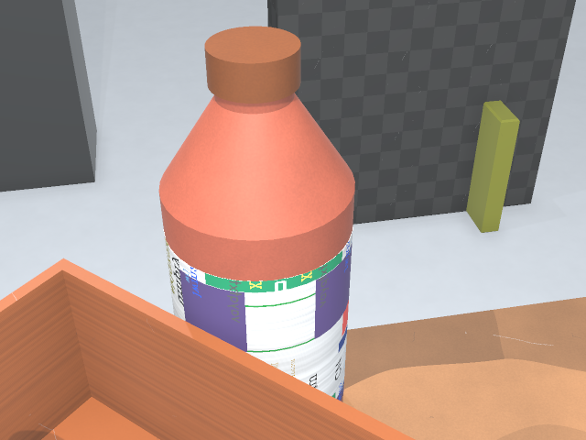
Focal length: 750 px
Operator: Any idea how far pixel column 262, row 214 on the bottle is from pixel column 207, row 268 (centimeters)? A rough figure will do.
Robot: Around 3 centimetres
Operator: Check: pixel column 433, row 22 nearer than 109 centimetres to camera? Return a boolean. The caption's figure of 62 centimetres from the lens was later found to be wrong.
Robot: False
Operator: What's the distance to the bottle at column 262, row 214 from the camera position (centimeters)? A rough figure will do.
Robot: Around 23 centimetres
